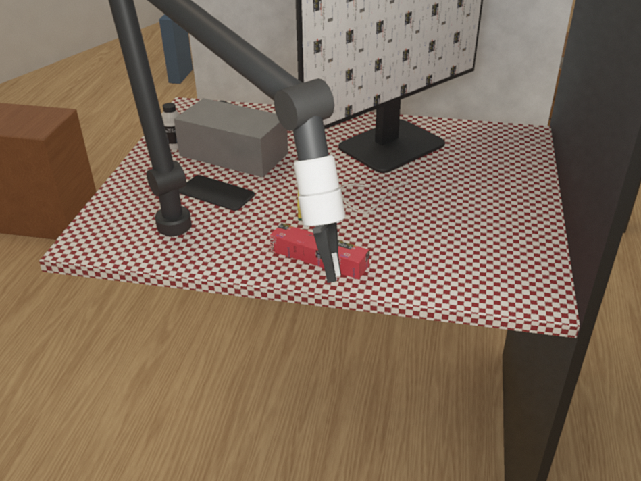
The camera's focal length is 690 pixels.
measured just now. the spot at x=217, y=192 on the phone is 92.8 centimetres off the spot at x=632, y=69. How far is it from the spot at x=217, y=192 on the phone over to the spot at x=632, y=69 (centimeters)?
92.8 centimetres.
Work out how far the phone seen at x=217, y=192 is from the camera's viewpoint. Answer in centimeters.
164 centimetres.
